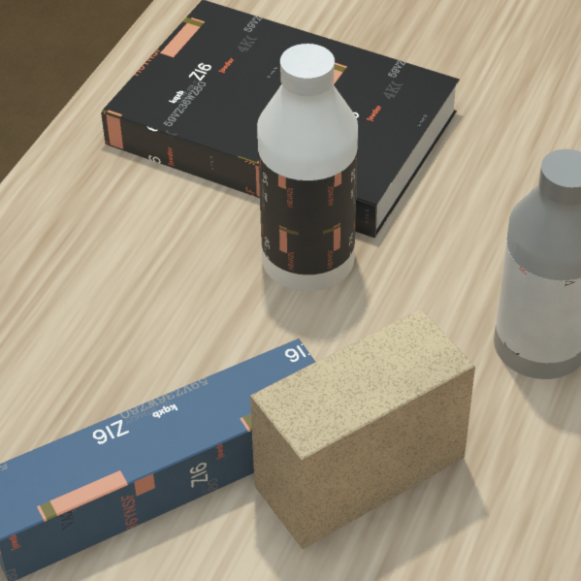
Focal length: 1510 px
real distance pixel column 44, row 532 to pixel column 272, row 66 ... 39 cm
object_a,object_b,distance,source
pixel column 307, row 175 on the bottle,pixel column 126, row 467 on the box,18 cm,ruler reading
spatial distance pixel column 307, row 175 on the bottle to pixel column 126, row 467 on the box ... 18 cm
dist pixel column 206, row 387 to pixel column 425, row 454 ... 12 cm
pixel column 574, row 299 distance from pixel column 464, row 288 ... 10 cm
